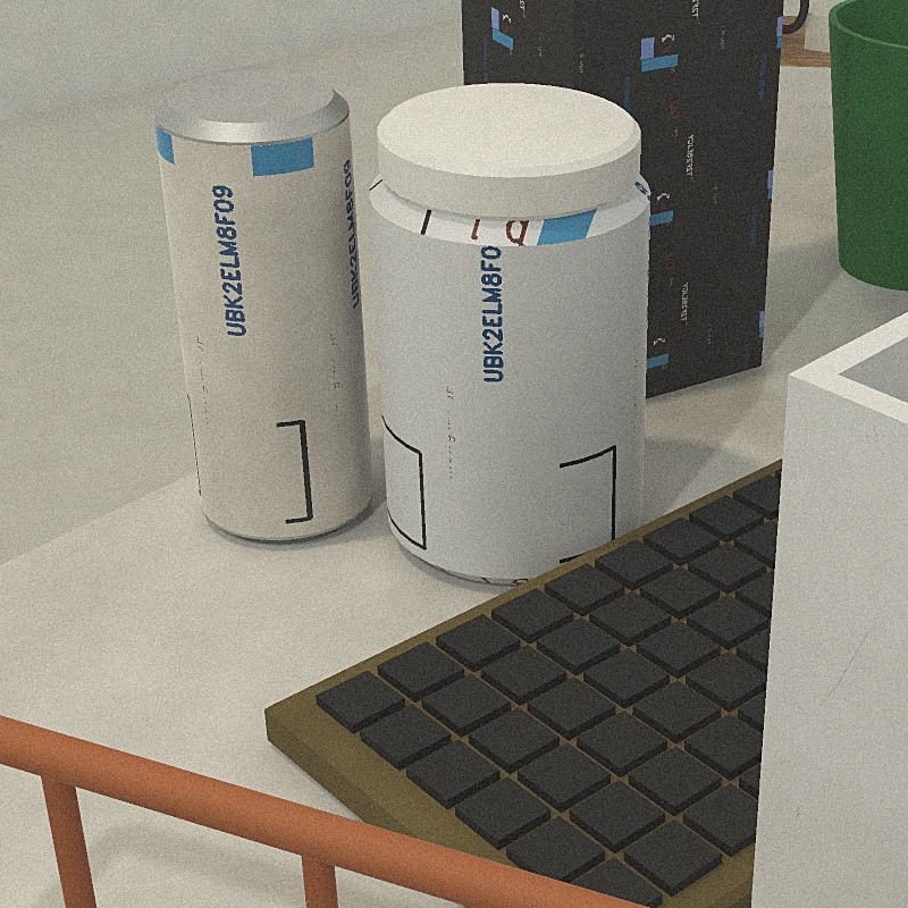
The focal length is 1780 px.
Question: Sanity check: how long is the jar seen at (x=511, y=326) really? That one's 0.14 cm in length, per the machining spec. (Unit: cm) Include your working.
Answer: 0.14 cm can't be right, so I'll go by the picture.
Distance ≈ 51.8 cm
Endpoints: (509, 83), (509, 583)
Span in the image = 583 − 83 = 500 px
Real span = distance × span in the image / focal length = 51.8 × 500 / 1780 = 14.6 cm
